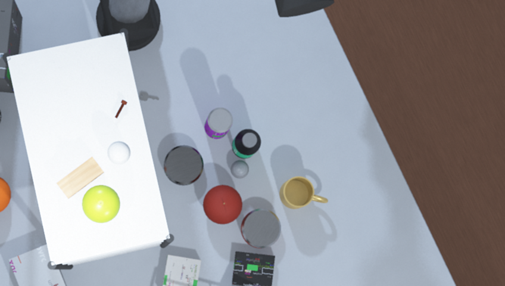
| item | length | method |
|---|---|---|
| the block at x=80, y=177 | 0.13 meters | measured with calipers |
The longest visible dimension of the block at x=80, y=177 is 0.13 meters.
